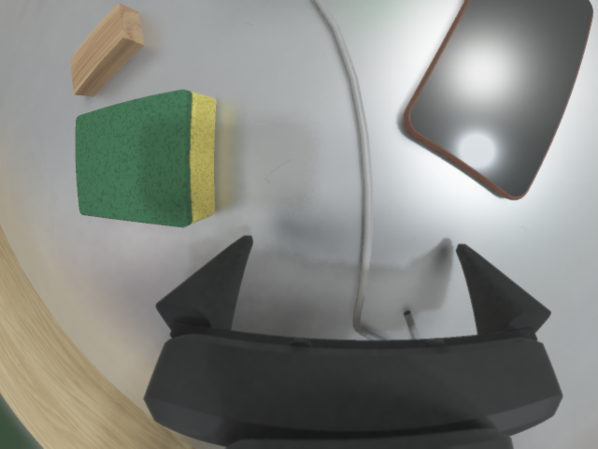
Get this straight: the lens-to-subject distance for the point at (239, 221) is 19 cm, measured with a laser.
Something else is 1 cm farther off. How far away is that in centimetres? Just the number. 20
